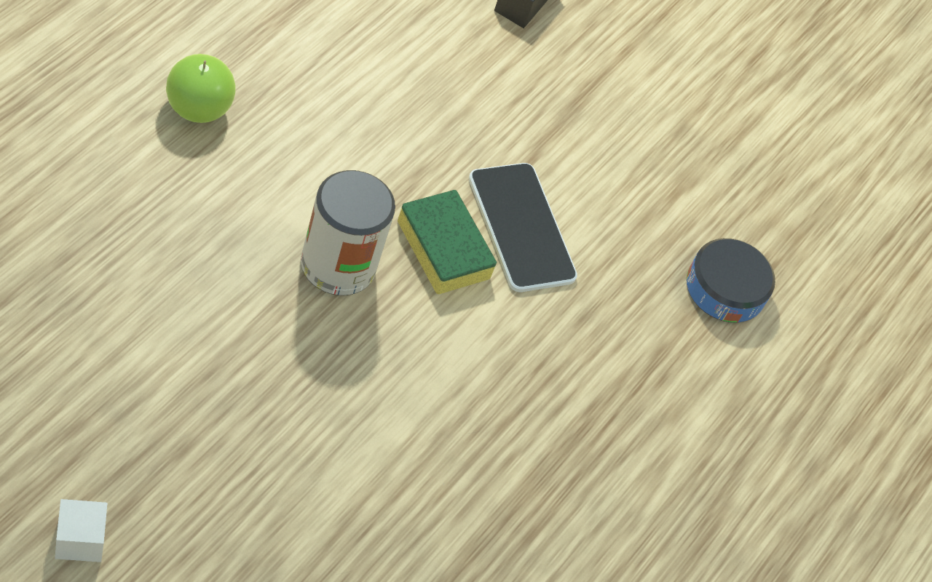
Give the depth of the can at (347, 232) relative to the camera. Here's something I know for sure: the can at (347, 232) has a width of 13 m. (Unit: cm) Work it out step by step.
13 m can't be right, so I'll go by the picture.
Real size ~ 7.2 cm
Edges: (310, 223), (384, 242)
Size in pixels = sqrt((384 - 310)**2 + (242 - 223)**2) = 76 px
Focal length ~ 1860 px
Depth = focal length * real size / size in pixels = 1860 * 7.2 / 76 = 176.2 cm
